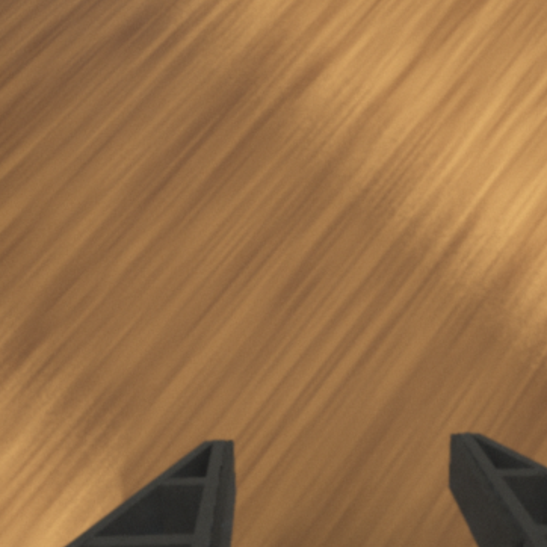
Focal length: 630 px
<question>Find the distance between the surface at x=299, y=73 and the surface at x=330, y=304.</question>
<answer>0.112m</answer>
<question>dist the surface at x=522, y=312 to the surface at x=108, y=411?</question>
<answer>0.164m</answer>
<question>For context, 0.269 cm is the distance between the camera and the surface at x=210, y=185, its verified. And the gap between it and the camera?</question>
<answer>About 0.269m, going by the photo. Is 0.269 cm a typo?</answer>
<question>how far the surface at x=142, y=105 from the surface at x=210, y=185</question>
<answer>0.053m</answer>
